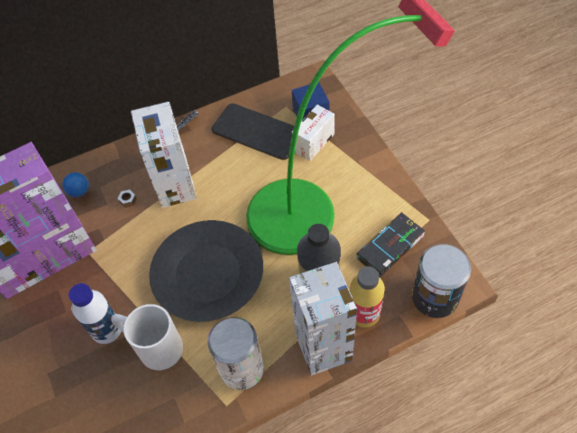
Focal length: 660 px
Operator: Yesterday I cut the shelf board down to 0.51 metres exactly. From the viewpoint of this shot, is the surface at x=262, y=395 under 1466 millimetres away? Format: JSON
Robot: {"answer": true}
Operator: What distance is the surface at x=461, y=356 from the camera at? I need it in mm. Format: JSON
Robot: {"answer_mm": 1879}
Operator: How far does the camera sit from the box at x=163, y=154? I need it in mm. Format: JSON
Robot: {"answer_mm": 1029}
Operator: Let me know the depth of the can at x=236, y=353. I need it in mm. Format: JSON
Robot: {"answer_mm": 868}
